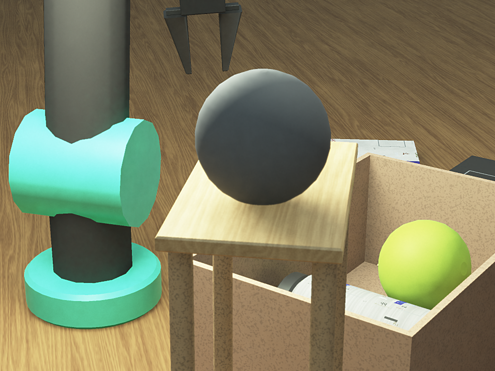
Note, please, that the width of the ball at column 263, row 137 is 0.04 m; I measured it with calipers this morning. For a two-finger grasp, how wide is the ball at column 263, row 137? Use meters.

0.04 m

